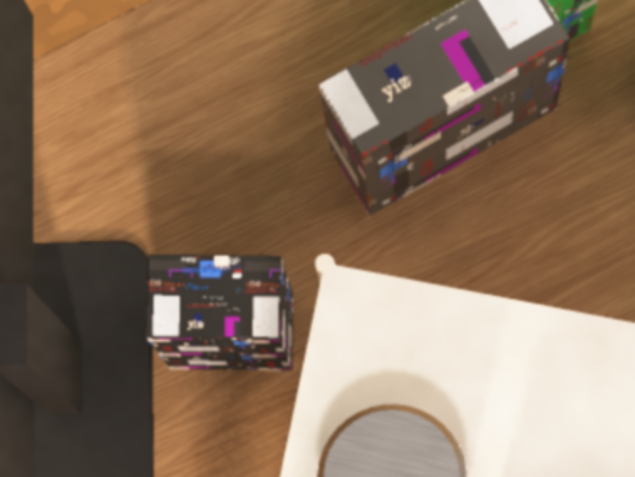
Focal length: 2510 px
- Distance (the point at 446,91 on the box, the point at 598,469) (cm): 43
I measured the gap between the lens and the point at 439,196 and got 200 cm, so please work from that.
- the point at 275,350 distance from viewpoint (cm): 187
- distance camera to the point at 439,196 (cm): 200
